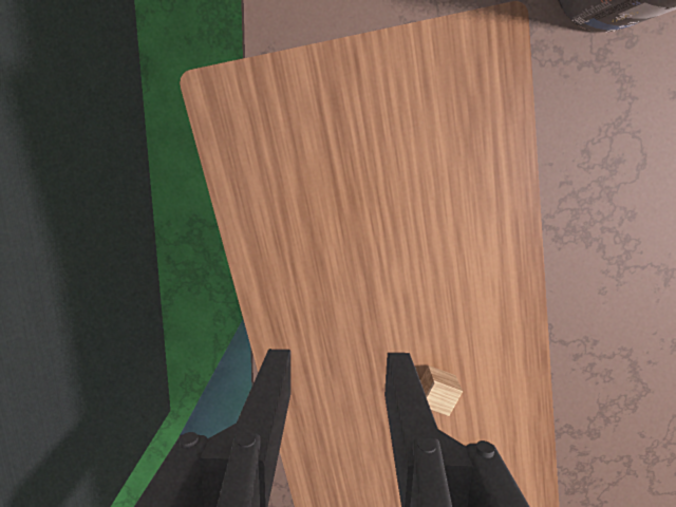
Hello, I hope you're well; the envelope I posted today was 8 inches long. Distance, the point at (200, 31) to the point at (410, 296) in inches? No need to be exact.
31 inches
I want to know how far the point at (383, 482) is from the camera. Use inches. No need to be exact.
15 inches
